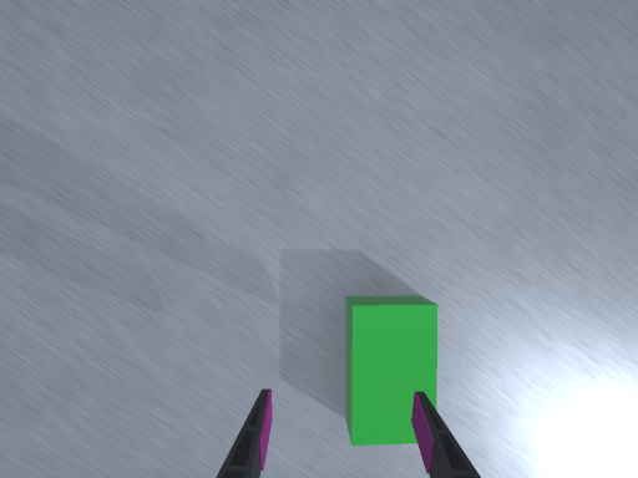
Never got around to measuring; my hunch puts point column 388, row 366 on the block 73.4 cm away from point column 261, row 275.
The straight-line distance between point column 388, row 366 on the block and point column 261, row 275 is 8.1 cm.
